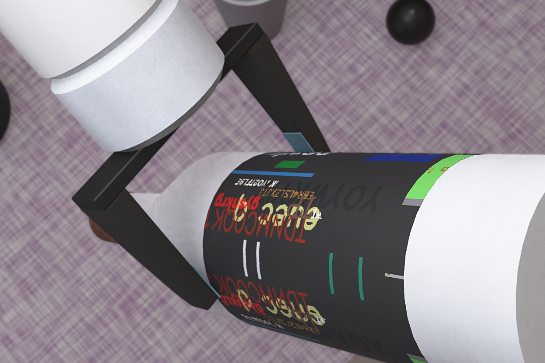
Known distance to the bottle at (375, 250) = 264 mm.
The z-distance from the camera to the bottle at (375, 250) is 264 mm.
